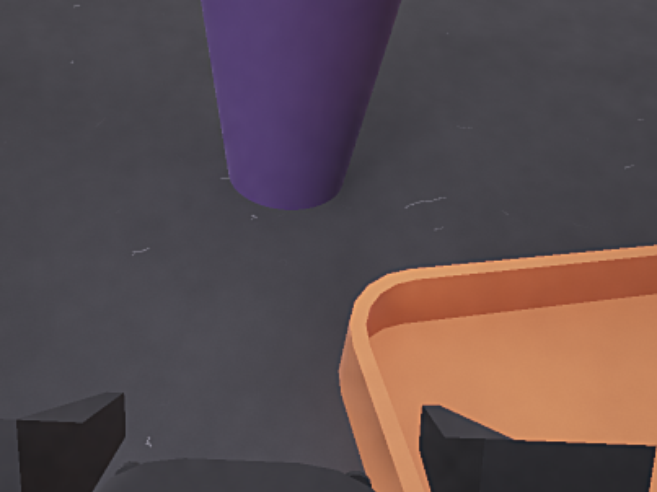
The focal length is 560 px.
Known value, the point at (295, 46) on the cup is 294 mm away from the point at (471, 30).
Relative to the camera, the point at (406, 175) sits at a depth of 297 mm.
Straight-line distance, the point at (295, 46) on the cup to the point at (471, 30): 294 mm.
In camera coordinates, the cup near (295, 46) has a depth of 204 mm.
